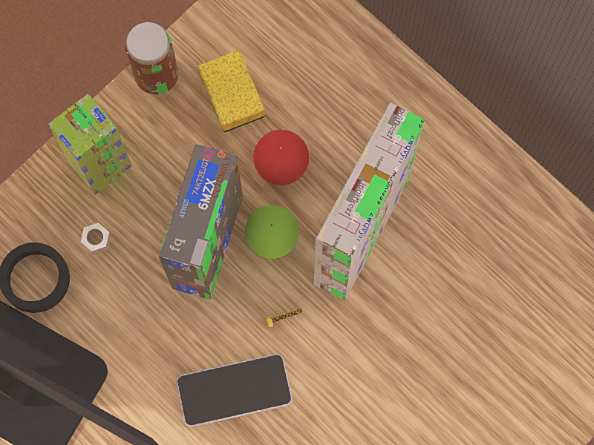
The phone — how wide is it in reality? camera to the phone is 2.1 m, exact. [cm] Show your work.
Distance from the camera = 210.0 cm (given)
Opposite edges: (228, 364), (239, 415)
Size in the image = √((239 − 228)² + (415 − 364)²) = 52 px
Focal length ≈ 1420 px
Actual size = distance from the camera × size in the image / focal length = 210.0 × 52 / 1420 = 7.7 cm
